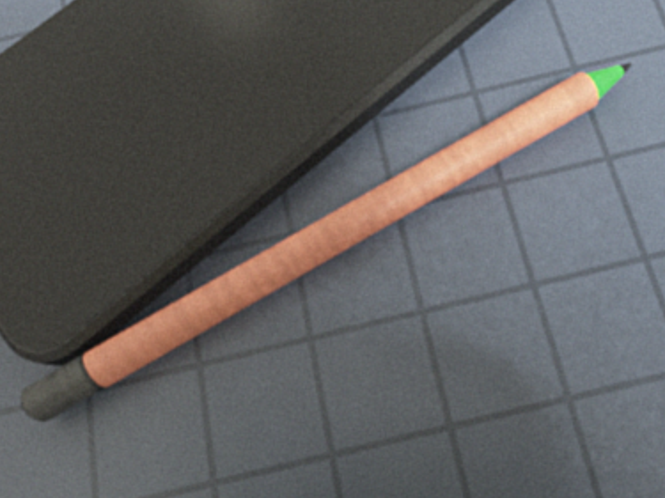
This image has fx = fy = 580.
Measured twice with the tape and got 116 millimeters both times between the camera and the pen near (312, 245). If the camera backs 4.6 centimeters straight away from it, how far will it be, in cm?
16.2 centimeters

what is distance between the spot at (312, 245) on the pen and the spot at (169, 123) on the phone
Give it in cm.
about 4.3 centimeters

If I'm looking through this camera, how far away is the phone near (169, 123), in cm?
about 13.1 centimeters

